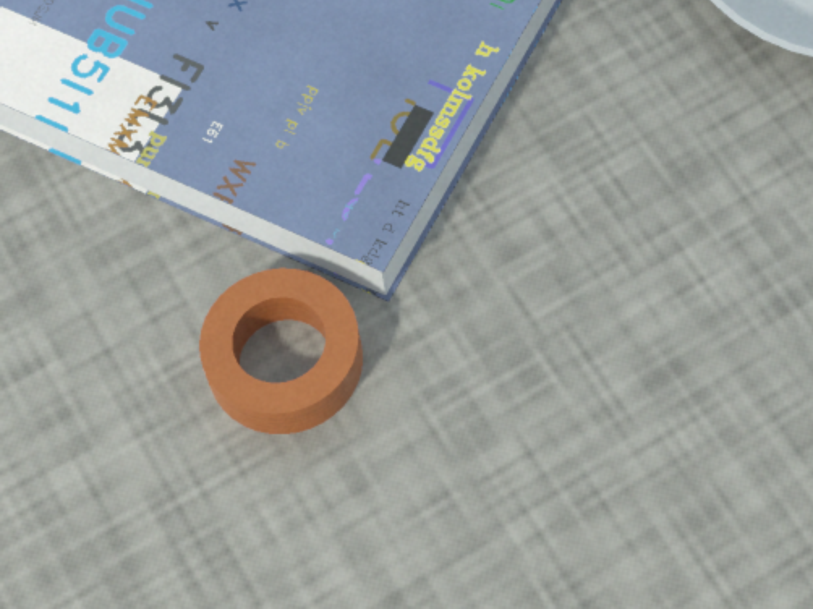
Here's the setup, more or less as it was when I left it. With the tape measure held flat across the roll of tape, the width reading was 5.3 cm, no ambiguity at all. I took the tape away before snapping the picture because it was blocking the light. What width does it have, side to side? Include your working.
Physical size = 5.3 cm, as given
There's nothing to calculate: the width is 5.3 cm.
